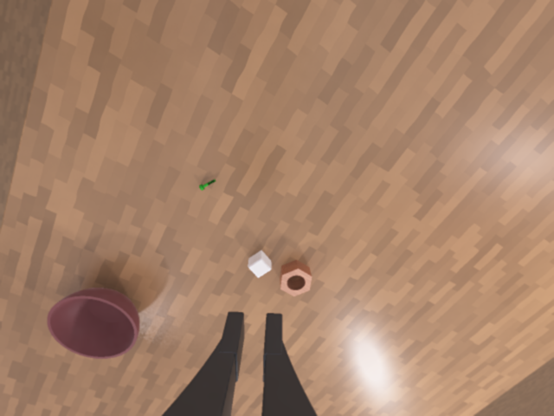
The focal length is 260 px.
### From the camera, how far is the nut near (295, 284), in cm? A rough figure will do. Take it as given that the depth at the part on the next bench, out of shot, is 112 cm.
29 cm

